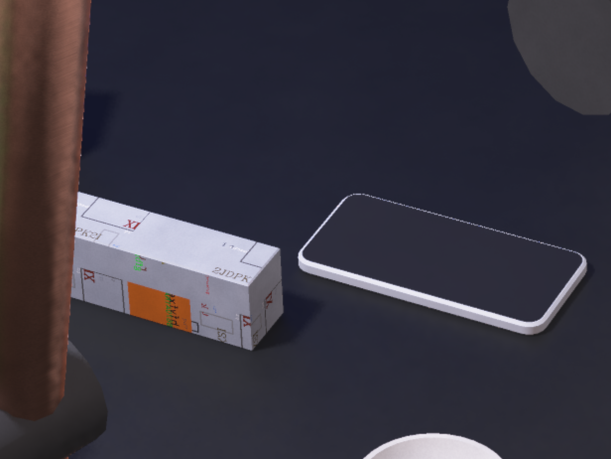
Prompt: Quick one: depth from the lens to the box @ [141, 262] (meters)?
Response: That's 1.9 meters.

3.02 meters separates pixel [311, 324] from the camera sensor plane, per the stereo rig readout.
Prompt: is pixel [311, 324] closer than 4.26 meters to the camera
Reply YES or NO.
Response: YES

